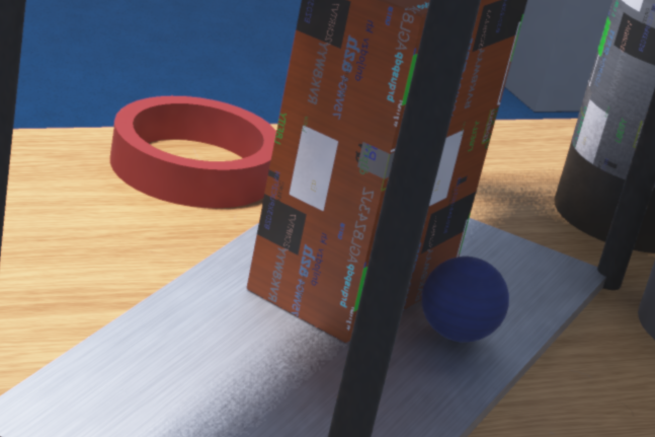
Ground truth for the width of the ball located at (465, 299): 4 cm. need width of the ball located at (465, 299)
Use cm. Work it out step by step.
True size: about 4.0 cm (from the question)
There's nothing to calculate: the width is 4.0 cm.
